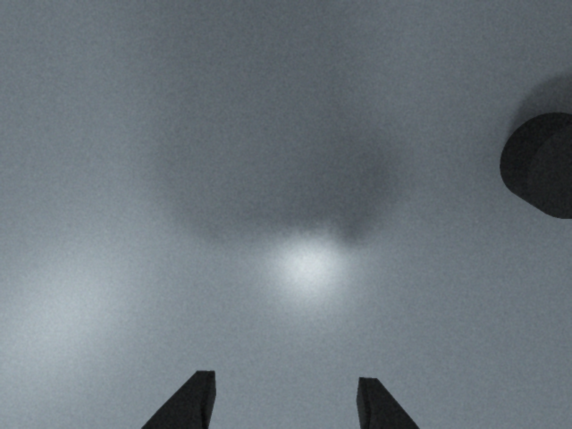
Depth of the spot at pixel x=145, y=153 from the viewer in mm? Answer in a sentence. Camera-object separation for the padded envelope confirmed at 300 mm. I'd say 173 mm.
